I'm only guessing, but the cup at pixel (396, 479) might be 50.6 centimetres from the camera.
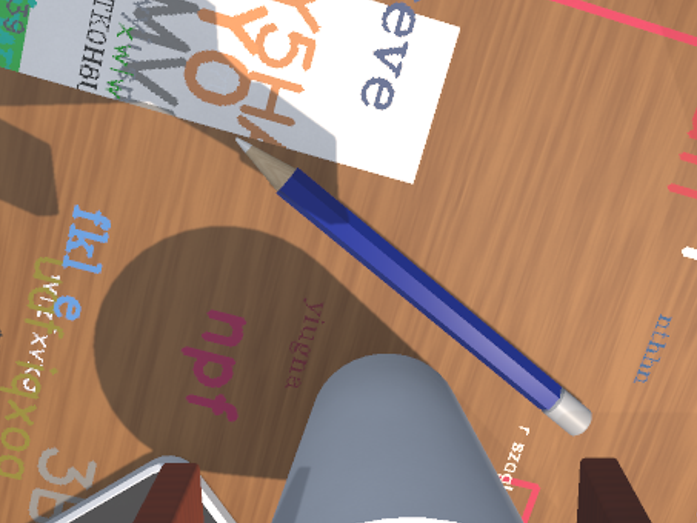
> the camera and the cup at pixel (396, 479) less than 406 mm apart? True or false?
true
